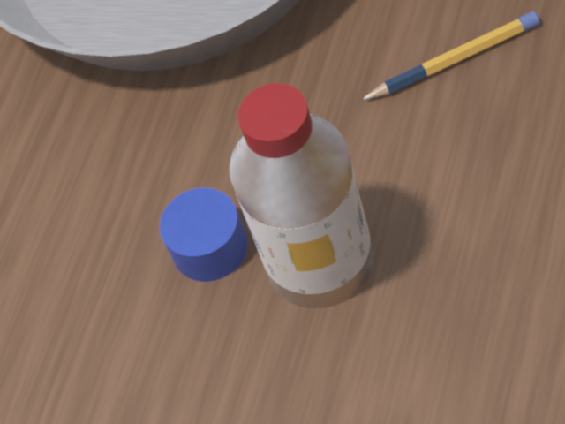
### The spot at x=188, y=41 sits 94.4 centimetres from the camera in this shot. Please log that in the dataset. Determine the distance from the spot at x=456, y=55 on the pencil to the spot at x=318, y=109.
I get 9.8 centimetres.

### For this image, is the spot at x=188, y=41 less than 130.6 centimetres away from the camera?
Yep.

